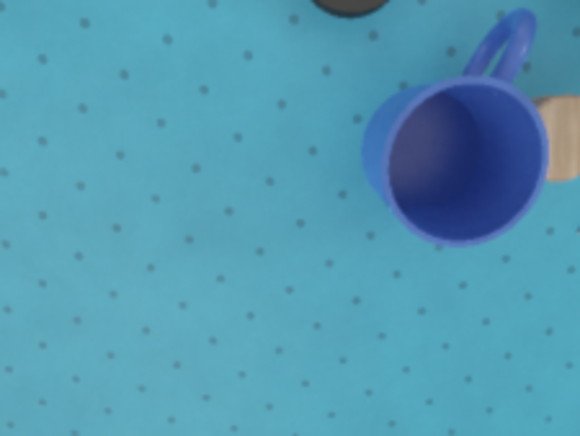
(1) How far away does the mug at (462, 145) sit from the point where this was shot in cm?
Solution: Around 28.3 centimeters
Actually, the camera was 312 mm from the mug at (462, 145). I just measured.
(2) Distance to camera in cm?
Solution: 31.2 centimeters
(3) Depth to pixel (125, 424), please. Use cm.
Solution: Around 36.8 centimeters
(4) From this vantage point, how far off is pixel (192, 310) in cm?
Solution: Around 34.7 centimeters
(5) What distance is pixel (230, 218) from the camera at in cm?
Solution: Around 33.2 centimeters
